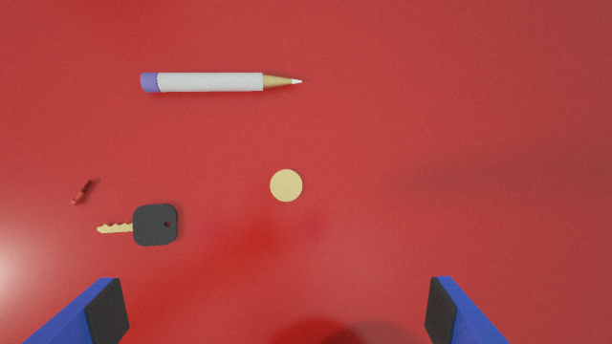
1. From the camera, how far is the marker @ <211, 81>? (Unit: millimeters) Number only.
194
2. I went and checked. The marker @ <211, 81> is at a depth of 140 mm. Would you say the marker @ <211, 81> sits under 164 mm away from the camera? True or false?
true
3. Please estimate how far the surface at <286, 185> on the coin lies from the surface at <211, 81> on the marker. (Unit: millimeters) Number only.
64
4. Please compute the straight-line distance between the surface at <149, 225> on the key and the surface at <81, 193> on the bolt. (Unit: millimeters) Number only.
34
